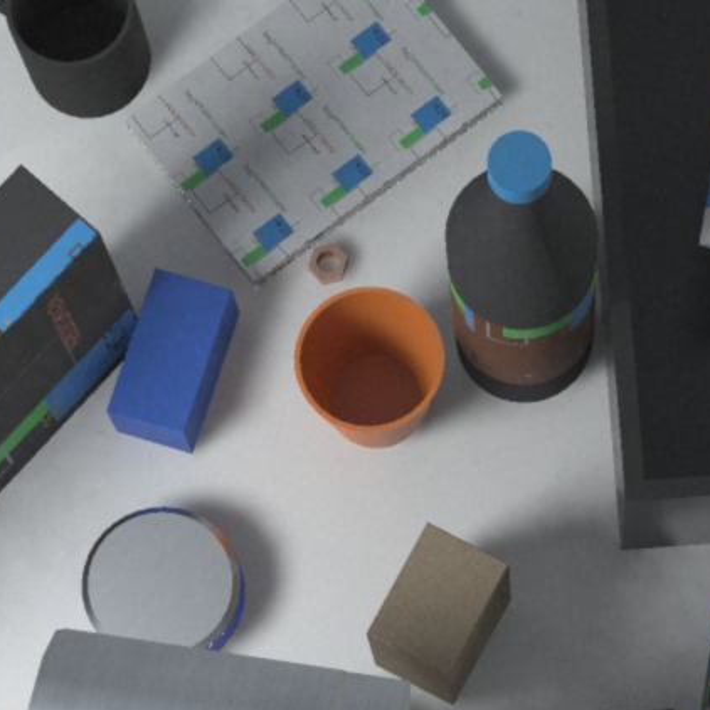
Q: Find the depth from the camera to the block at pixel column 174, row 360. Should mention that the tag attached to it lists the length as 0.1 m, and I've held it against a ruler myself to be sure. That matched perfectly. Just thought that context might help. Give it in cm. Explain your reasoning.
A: Real size = 10.0 cm (as stated)
Opposite edges: (147, 439), (200, 281)
Size in the image = sqrt((200 - 147)**2 + (439 - 281)**2) = 167 px
Focal length ~ 3370 px
Distance = focal length * real size / size in the image = 3370 * 10.0 / 167 = 201.8 cm
